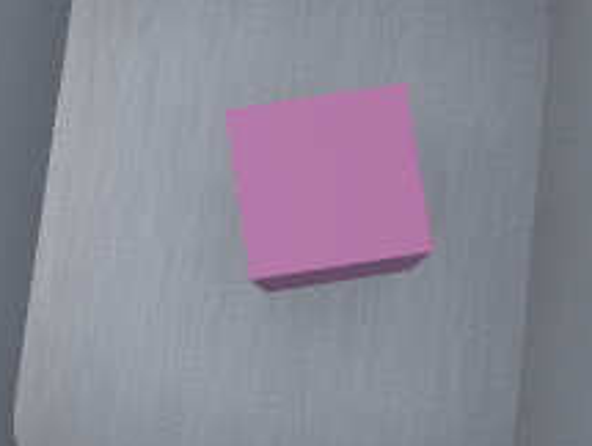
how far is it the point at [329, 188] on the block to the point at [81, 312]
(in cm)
9.2 cm or so.
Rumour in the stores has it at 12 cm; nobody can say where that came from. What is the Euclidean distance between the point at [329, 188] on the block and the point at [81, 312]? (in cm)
roughly 9.2 cm
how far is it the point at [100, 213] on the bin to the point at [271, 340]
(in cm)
6.1 cm
